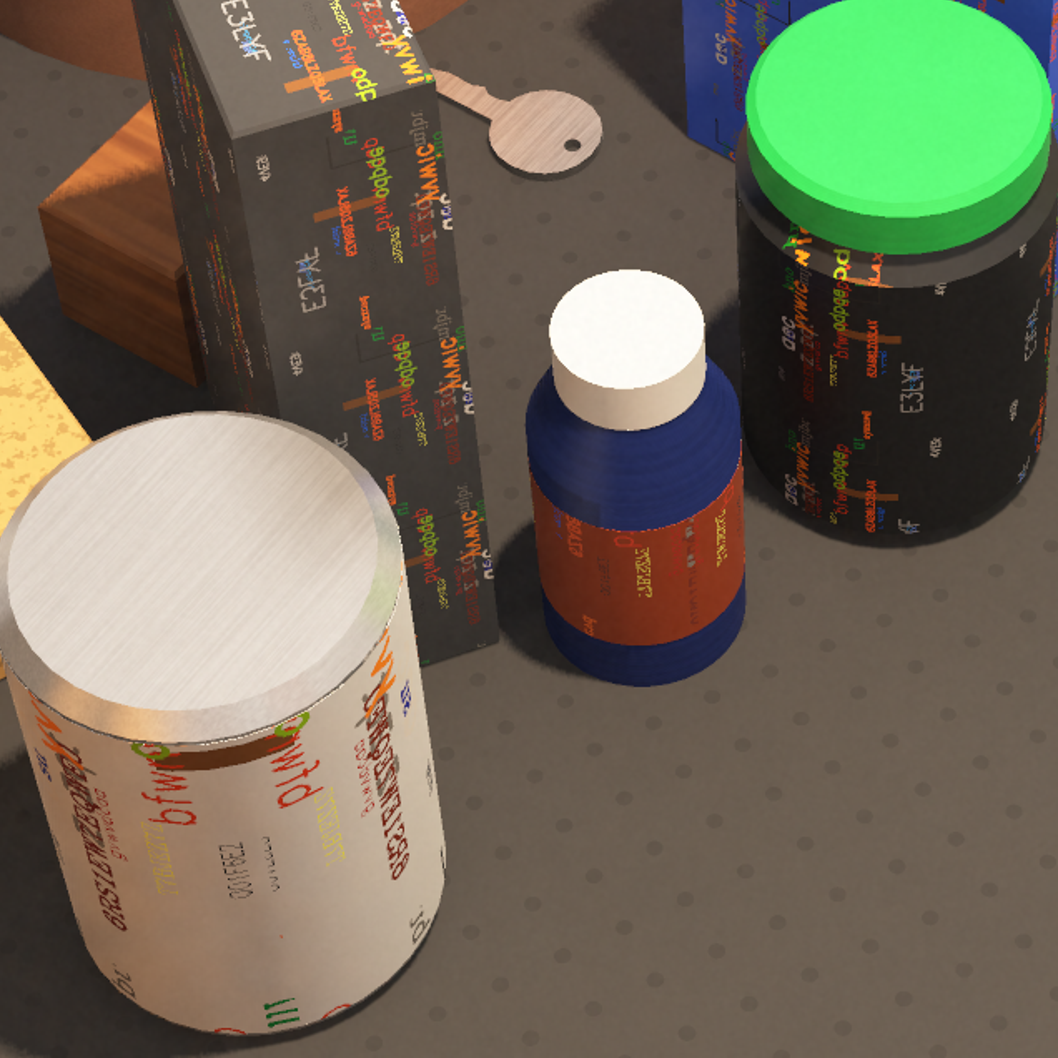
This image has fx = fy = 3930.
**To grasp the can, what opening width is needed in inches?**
2.8

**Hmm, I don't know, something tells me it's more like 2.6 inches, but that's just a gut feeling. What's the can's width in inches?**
2.8

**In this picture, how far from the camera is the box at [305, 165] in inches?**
27.5

